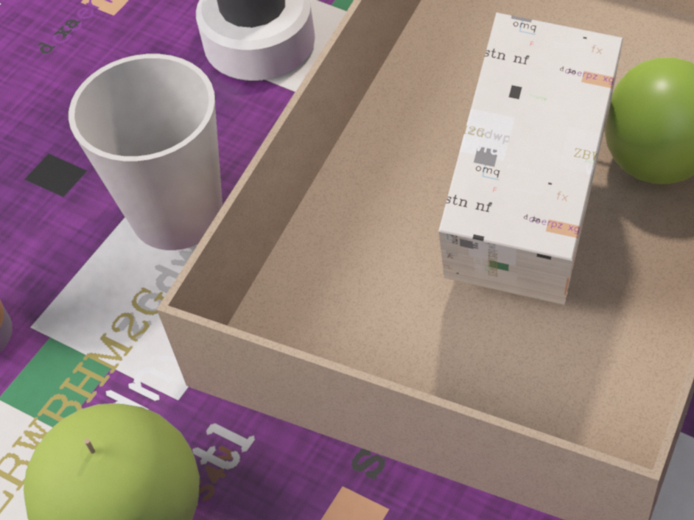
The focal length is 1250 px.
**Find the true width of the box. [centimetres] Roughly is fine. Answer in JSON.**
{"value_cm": 7}

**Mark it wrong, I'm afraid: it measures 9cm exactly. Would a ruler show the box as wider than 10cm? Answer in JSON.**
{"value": false}

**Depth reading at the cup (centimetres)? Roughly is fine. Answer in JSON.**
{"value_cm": 95}

